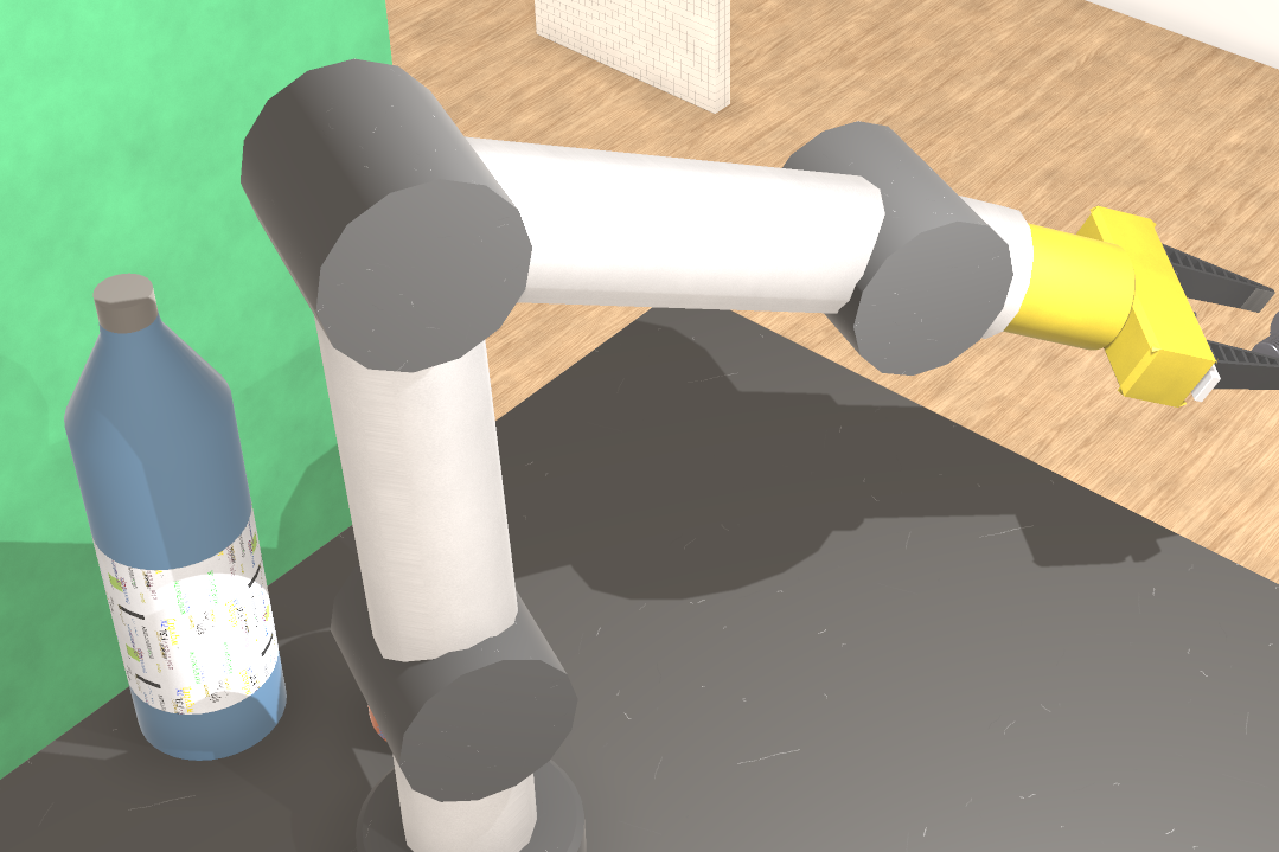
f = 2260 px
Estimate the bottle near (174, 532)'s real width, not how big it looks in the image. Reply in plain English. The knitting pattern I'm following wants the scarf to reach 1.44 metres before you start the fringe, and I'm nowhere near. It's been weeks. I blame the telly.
I'd say 0.09 metres.
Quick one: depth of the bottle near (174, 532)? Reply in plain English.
Roughly 1.21 metres from the viewpoint.
